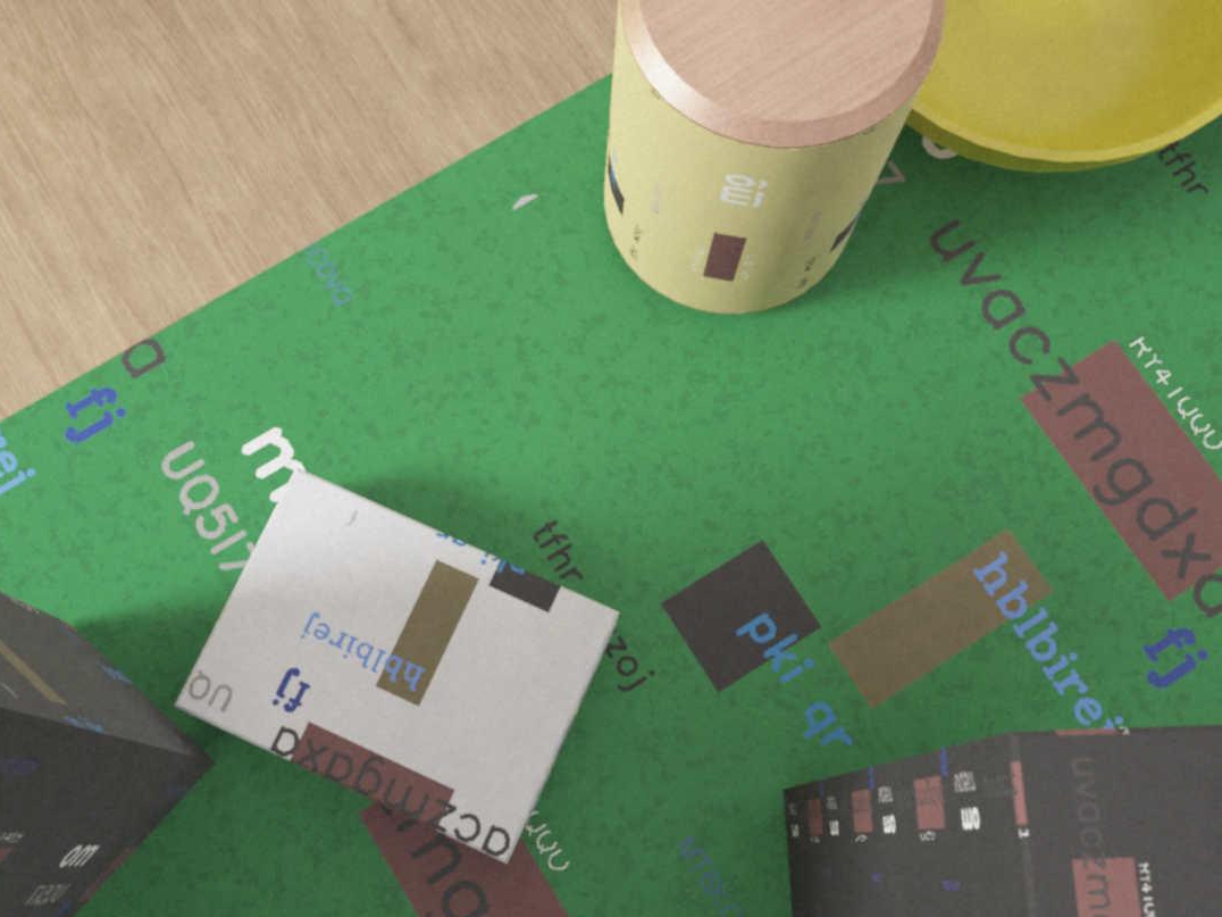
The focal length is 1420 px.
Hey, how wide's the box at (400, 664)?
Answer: Approximately 9.5cm
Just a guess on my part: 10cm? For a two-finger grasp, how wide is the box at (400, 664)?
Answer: Approximately 9.5cm
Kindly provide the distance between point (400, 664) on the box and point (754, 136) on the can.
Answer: Approximately 15.8cm
